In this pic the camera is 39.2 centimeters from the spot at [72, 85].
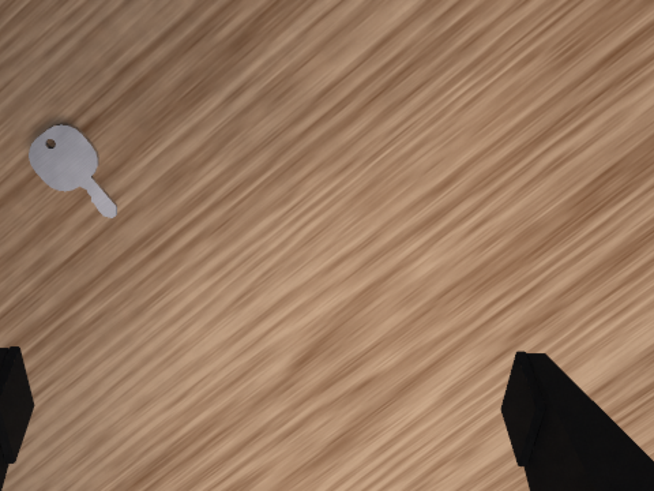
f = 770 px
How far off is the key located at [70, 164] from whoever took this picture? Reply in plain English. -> The depth of the key located at [70, 164] is 40 centimeters.
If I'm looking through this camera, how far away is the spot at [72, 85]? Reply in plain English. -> In camera coordinates, the spot at [72, 85] has a depth of 39.2 centimeters.
